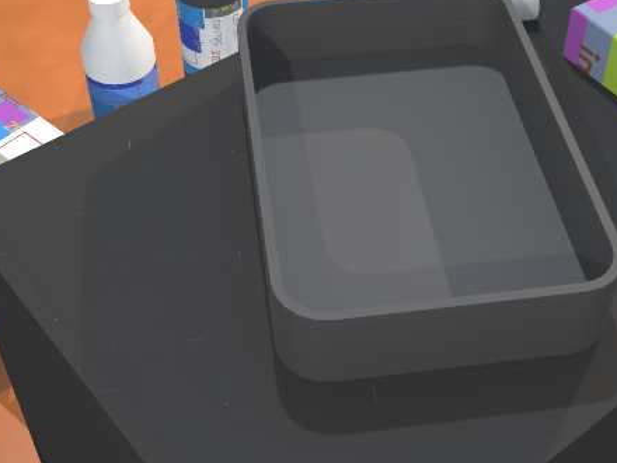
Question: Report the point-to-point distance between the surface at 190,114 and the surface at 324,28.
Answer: I get 77 millimetres.

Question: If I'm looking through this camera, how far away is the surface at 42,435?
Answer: Roughly 565 millimetres.

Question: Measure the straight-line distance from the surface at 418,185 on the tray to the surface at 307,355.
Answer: Just about 110 millimetres.

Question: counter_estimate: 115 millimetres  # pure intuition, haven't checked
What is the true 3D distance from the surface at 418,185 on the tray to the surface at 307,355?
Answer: About 110 millimetres, straight-line.

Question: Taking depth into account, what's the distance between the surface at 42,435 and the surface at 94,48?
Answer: About 335 millimetres.

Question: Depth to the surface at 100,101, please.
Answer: 825 millimetres, roughly.

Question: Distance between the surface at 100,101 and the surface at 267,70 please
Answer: Approximately 342 millimetres.

